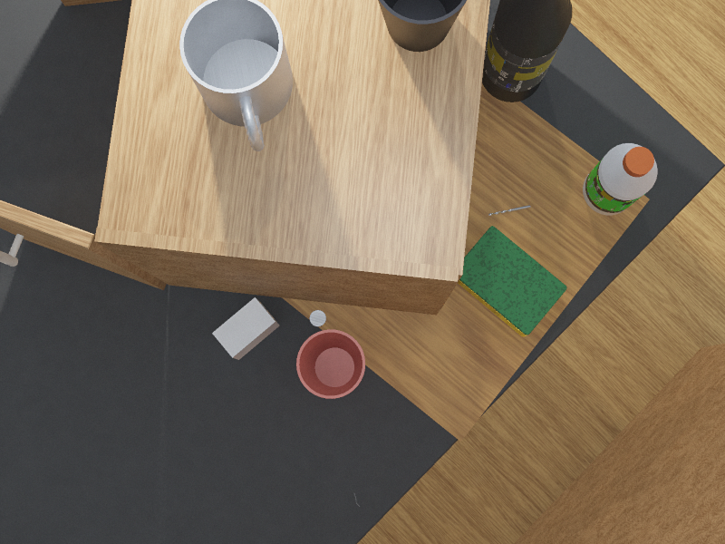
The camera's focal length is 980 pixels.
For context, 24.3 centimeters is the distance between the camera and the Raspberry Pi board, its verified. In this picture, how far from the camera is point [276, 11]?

88.6 centimeters.

